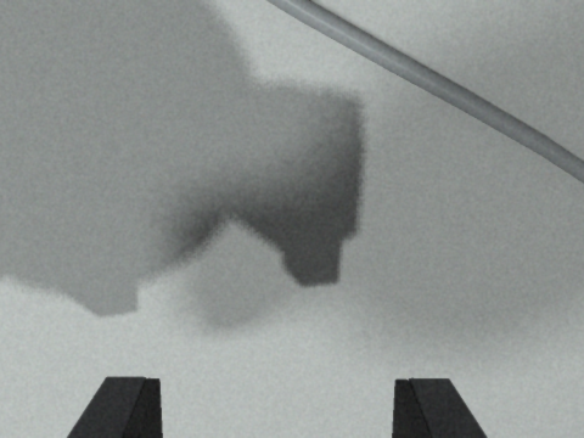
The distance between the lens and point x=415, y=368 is 185 millimetres.
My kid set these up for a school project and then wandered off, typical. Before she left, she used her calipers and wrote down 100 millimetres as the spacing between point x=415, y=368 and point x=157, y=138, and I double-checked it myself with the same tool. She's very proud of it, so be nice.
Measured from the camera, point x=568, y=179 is 178 millimetres away.
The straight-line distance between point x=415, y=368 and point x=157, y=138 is 100 millimetres.
